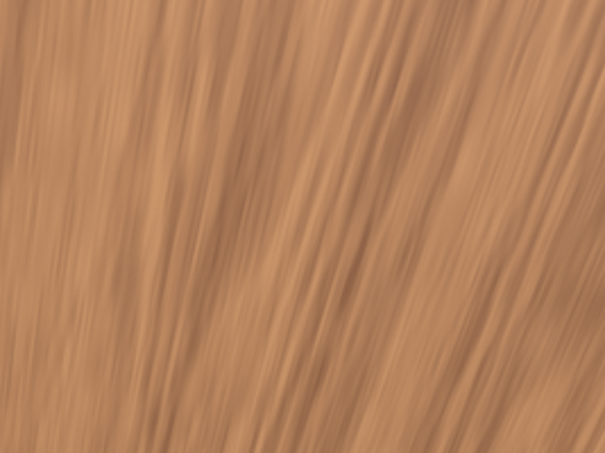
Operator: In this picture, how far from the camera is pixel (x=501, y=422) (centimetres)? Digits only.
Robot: 18.6
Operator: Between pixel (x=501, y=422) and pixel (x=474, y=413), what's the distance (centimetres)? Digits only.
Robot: 0.7
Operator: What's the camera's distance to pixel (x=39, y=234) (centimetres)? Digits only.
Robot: 17.9
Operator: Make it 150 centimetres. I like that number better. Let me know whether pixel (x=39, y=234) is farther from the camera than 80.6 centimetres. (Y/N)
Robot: N
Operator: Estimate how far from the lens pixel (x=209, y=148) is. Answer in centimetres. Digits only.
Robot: 17.1
